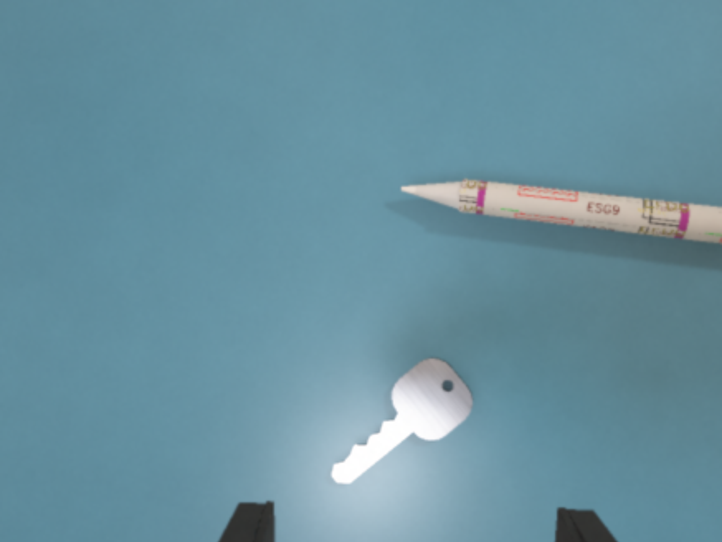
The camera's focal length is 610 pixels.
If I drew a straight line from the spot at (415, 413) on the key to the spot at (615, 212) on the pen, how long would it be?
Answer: 9 cm.
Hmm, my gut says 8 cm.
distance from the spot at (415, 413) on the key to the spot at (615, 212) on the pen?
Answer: 9 cm.
